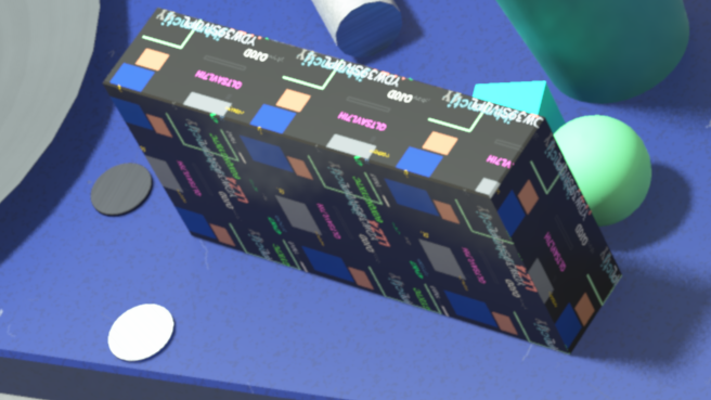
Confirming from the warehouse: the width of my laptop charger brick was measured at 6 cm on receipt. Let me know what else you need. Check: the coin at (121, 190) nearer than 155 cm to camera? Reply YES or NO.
NO.
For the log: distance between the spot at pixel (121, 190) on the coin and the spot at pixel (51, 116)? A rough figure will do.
Around 4 cm.
